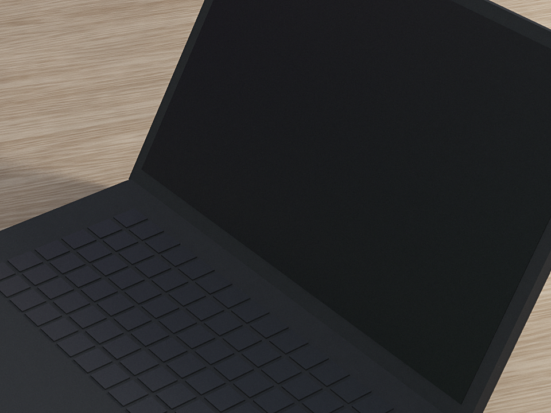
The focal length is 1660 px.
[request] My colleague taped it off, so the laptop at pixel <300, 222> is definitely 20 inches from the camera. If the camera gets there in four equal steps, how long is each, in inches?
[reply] 5 inches
